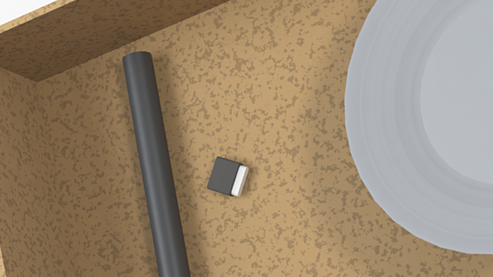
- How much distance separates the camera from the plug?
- Looks like 1.3 m.
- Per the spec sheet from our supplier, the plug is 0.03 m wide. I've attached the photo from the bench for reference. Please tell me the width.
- From what you told me, 0.03 m.
